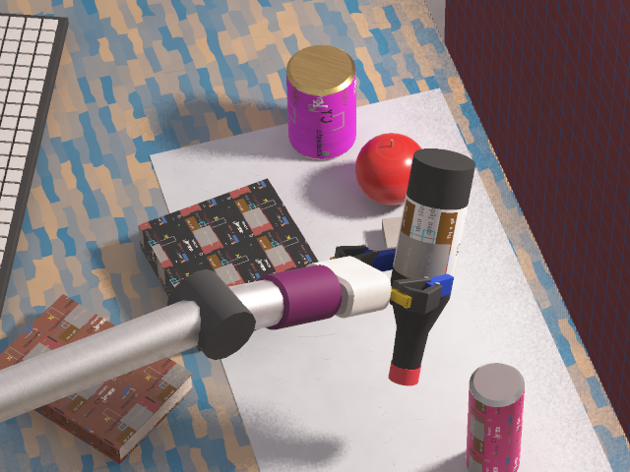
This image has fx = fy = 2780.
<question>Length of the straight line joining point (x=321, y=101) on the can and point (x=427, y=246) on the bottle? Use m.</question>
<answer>Roughly 0.3 m</answer>
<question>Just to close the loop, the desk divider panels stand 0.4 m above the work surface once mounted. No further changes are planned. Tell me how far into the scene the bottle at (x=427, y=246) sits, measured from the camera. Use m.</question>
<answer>Roughly 2.6 m</answer>
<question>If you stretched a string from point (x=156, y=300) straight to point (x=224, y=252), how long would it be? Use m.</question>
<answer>Roughly 0.1 m</answer>
